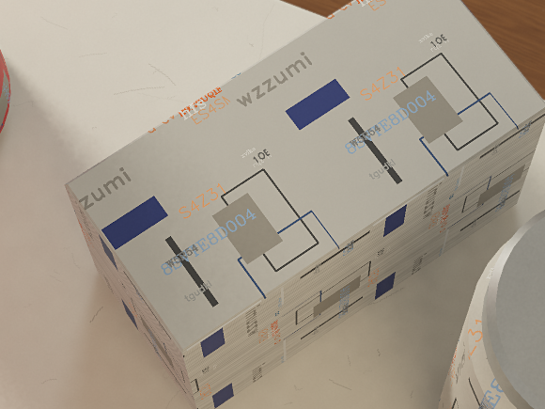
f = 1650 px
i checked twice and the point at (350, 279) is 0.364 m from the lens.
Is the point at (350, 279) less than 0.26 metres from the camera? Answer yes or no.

no

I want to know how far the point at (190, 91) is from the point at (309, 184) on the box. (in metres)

Straight line: 0.082 metres.

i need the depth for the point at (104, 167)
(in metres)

The camera is 0.345 metres from the point at (104, 167).

